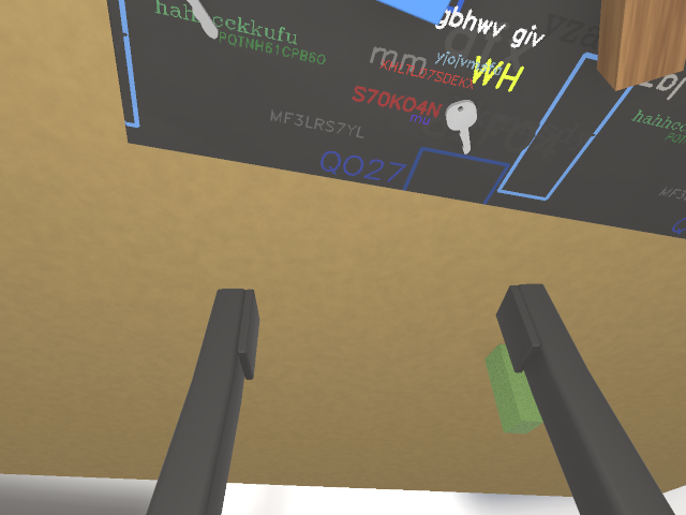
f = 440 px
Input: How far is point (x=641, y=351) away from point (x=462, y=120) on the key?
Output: 265 centimetres
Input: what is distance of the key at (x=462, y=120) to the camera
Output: 32 centimetres
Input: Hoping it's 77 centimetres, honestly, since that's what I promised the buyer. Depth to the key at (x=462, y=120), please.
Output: 32 centimetres
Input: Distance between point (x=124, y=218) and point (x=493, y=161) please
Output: 153 centimetres
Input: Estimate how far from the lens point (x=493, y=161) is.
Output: 35 centimetres
